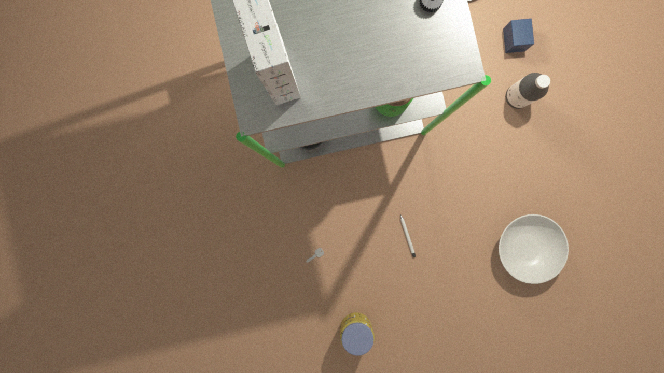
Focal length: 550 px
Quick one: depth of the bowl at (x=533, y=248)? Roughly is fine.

1.4 m

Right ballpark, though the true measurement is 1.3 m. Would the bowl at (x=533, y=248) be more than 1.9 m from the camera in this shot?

nope

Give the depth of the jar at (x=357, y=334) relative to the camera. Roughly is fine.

1.2 m

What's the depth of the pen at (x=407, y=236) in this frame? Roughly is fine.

1.3 m

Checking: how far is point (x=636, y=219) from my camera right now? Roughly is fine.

1.3 m

